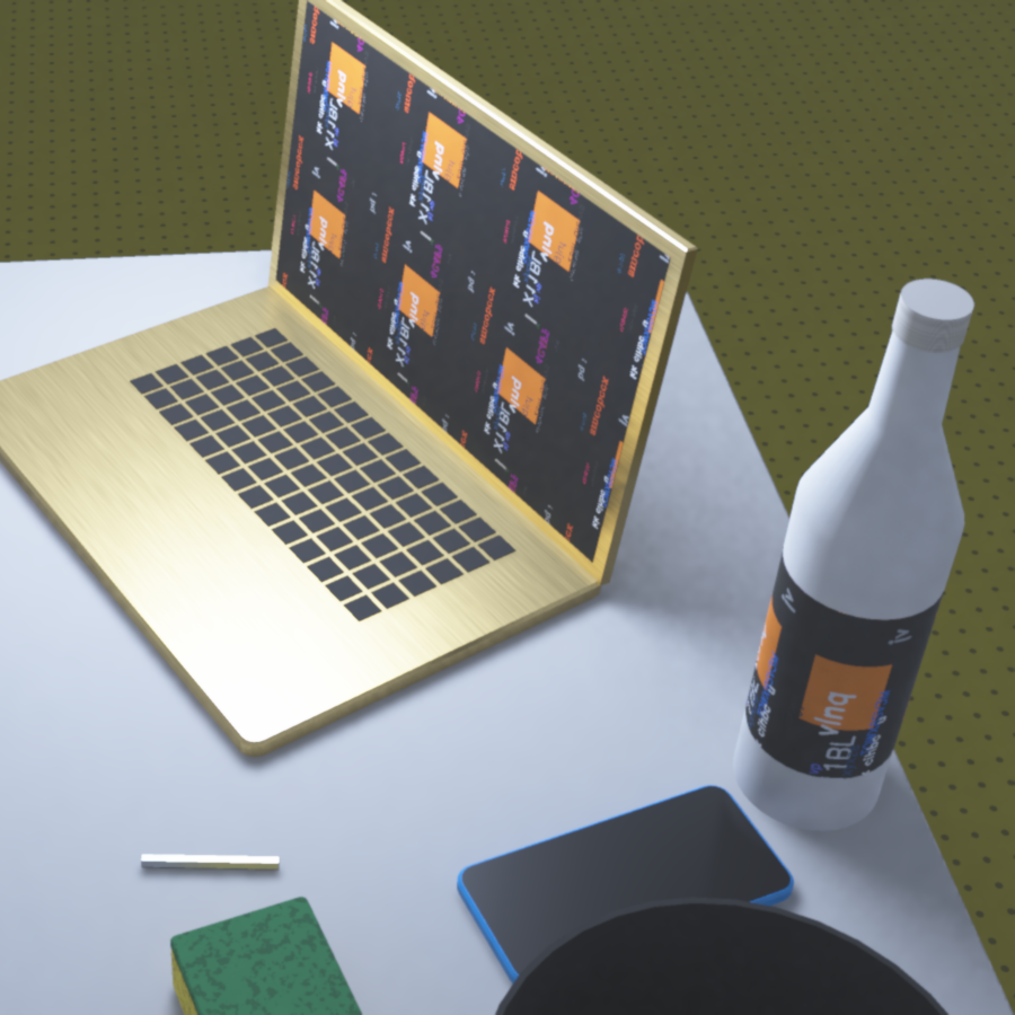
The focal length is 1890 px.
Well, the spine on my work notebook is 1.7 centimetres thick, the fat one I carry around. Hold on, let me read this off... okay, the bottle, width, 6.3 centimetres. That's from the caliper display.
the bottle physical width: 6.3 centimetres
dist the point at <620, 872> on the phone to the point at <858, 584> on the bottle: 16.2 centimetres
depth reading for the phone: 79.6 centimetres
